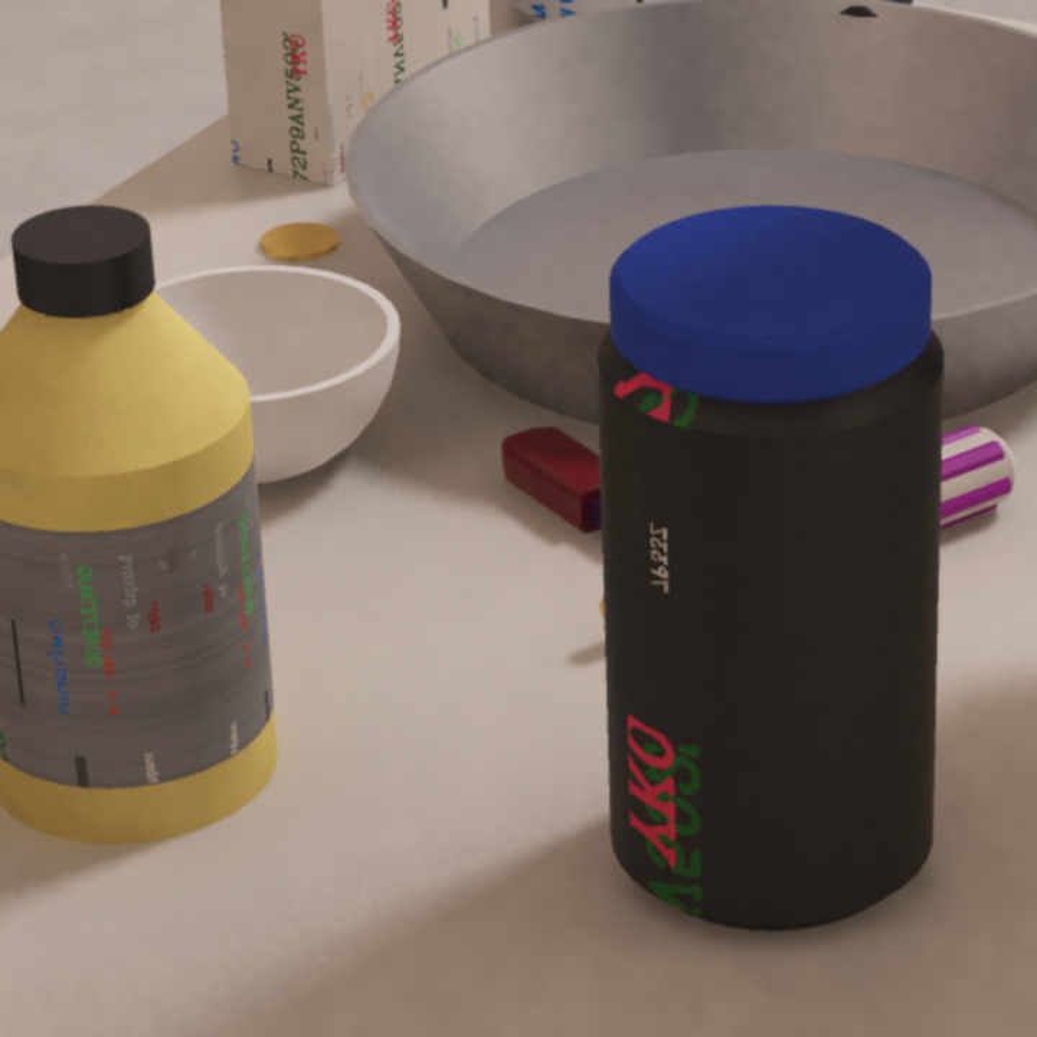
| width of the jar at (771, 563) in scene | 0.07 m |
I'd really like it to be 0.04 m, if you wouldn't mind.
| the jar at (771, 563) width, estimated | 0.07 m |
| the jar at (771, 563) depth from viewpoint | 0.77 m |
